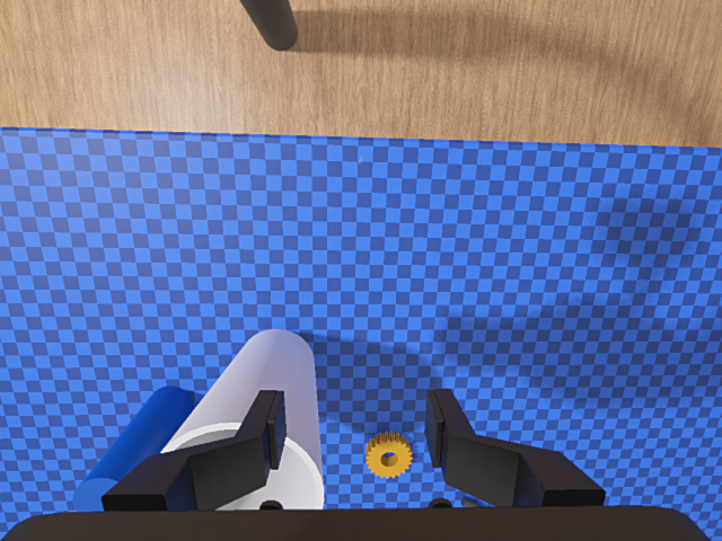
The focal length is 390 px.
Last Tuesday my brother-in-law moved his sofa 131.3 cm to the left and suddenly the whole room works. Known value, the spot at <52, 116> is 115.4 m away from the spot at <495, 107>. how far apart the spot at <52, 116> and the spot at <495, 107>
Roughly 115.4 cm. The 115.4 m figure must have the wrong number or unit.
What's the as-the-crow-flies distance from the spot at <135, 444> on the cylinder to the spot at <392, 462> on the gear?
about 17.2 cm
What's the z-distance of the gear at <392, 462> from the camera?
about 29.1 cm
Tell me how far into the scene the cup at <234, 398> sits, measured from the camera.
about 17.1 cm
